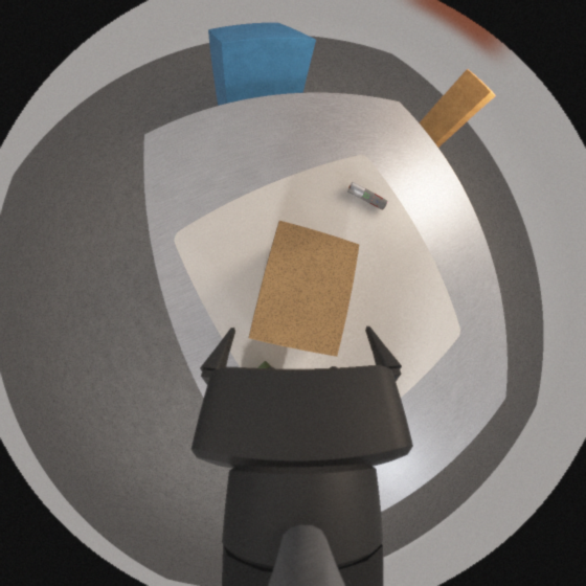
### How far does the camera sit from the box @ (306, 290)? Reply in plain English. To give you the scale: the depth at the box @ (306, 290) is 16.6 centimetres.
16.6 centimetres from the camera.

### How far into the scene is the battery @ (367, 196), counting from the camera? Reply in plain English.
It's 24.8 centimetres away.

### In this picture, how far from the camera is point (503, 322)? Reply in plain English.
30.1 centimetres.

